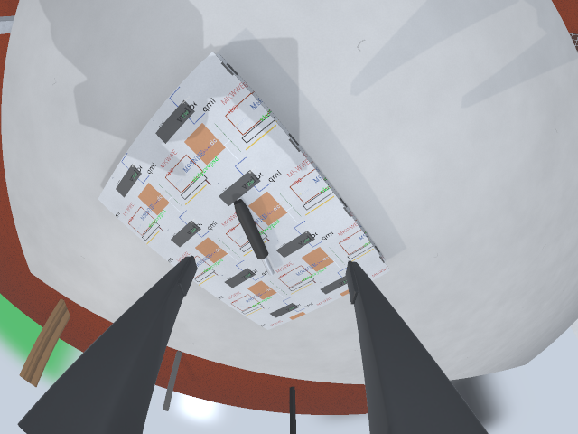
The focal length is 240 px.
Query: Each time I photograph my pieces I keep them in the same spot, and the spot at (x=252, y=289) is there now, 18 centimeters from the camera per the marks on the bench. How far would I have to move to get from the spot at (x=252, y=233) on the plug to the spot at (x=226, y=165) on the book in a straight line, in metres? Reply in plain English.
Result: From the spot at (x=252, y=233) on the plug to the spot at (x=226, y=165) on the book it is 0.042m.
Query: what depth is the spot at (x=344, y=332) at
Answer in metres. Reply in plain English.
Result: The depth of the spot at (x=344, y=332) is 0.242m.
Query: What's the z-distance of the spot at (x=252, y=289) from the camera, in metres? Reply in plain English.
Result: Relative to the camera, the spot at (x=252, y=289) sits at a depth of 0.18m.
